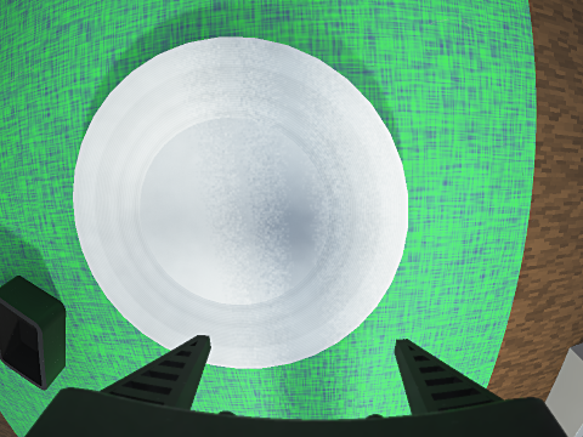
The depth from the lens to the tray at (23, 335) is 283 mm.
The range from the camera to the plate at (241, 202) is 232 mm.
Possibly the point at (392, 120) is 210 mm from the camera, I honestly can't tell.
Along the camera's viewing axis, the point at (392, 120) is 217 mm out.
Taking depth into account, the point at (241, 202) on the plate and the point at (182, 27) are 134 mm apart.
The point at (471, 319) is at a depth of 261 mm.
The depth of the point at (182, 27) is 201 mm.
